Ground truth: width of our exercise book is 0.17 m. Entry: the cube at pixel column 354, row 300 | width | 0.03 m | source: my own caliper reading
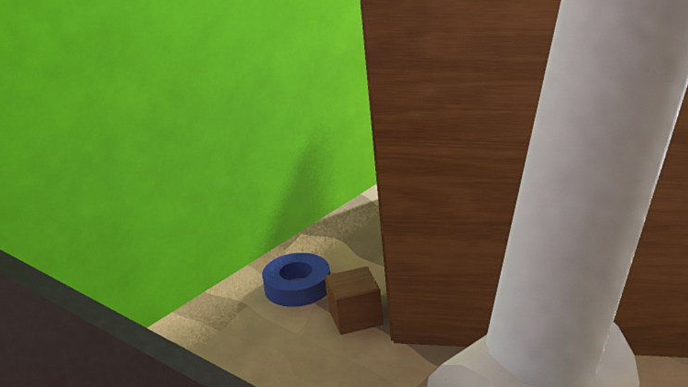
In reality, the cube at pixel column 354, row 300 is 0.03 m wide.
